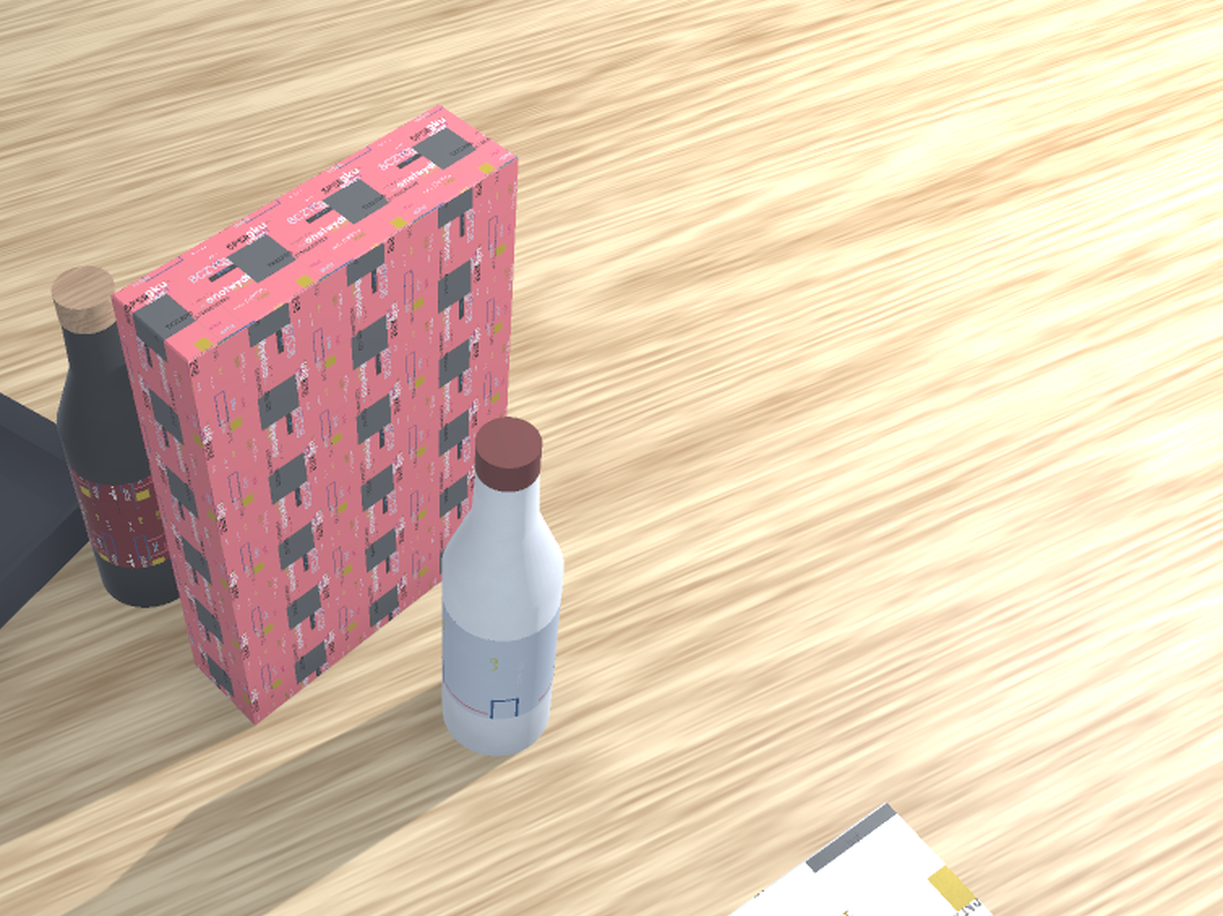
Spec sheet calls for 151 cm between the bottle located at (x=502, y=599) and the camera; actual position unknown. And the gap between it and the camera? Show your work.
Real size ≈ 5.7 cm
Edges: (443, 586), (562, 586)
Size in the image = 562 - 443 = 119 px
Focal length ≈ 1560 px
Depth = focal length × real size / size in the image = 1560 × 5.7 / 119 = 74.7 cm
